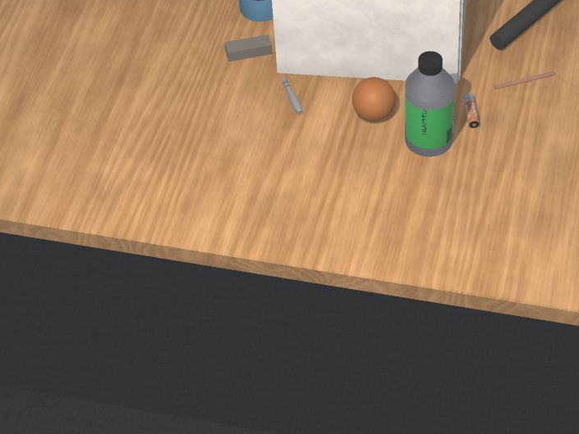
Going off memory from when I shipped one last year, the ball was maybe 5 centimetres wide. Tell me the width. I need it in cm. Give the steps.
Distance from the camera ≈ 218.0 cm
Opposite edges: (352, 99), (395, 99)
Apparent size = 395 − 352 = 43 px
Focal length ≈ 1710 px
Real size = distance from the camera × apparent size ÷ focal length = 218.0 × 43 ÷ 1710 = 5.5 cm
